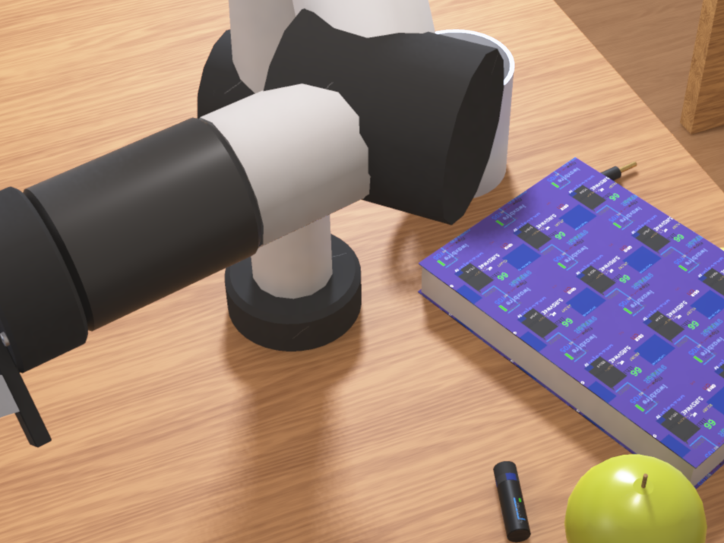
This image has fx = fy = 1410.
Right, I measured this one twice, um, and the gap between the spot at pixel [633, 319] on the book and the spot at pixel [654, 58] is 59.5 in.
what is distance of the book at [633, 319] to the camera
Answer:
About 28.9 in.
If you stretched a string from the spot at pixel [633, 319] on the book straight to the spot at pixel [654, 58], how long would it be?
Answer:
59.5 in.
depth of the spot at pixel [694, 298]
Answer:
About 29.3 in.
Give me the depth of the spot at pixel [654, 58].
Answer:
About 85.4 in.
